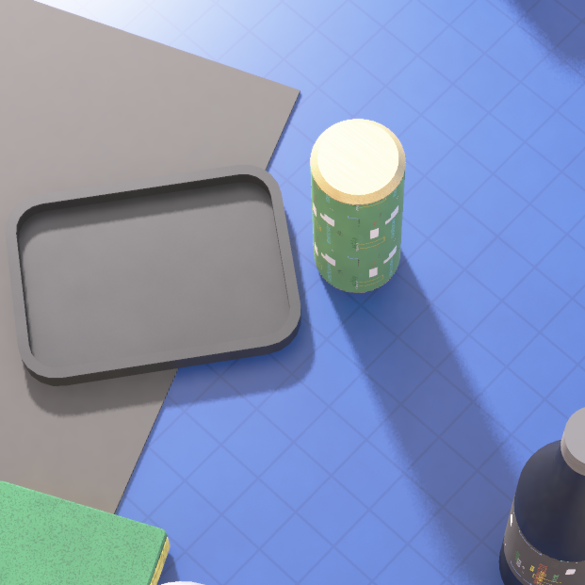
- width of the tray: 16.9 cm
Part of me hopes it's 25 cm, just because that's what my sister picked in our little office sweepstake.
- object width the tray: 16.9 cm
